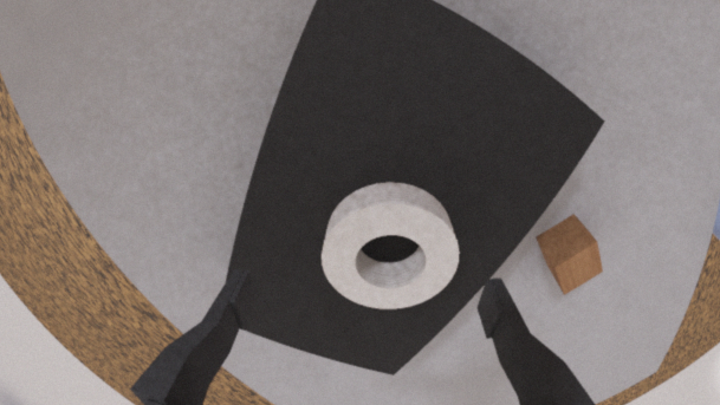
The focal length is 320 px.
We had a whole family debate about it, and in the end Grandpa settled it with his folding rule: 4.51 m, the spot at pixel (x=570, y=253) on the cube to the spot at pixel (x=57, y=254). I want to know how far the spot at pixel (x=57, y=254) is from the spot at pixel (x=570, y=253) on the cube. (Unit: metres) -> It comes to 4.51 m.
